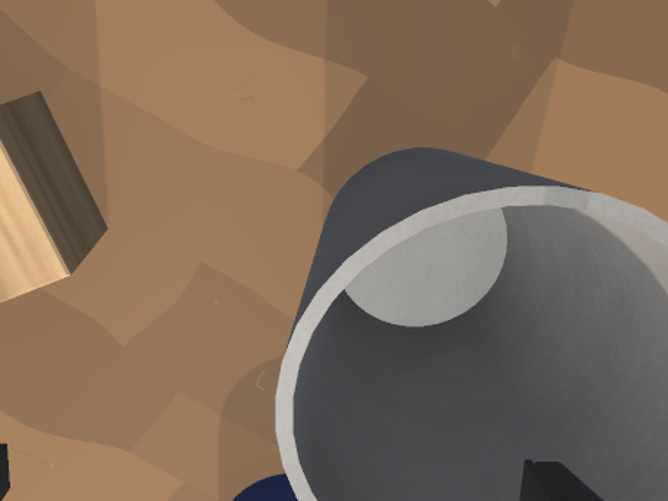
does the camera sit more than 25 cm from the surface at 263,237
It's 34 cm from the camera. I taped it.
yes
